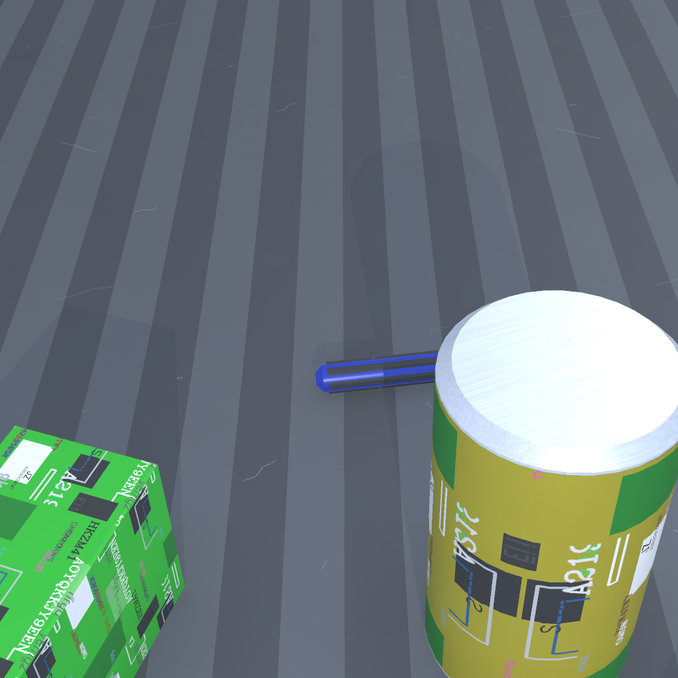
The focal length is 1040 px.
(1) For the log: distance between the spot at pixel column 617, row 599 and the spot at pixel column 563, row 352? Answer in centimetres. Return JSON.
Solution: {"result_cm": 7.2}
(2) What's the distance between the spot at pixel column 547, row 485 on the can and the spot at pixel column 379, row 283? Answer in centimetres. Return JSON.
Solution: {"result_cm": 24.6}
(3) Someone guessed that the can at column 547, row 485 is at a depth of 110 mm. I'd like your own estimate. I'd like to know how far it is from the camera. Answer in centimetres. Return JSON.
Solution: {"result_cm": 24.7}
